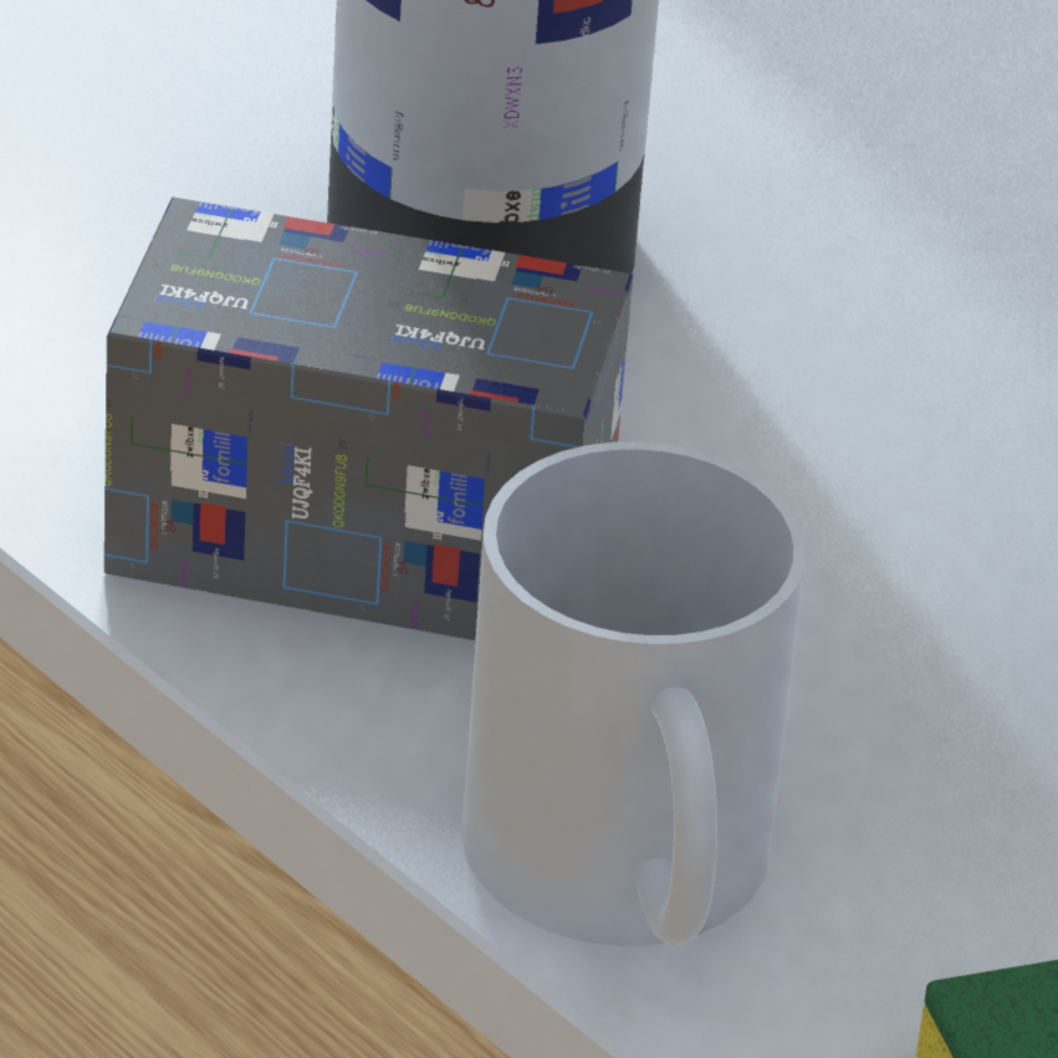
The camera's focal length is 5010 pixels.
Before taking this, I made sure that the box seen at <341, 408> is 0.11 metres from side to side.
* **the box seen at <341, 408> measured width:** 0.11 metres
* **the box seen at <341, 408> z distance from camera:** 1.21 metres
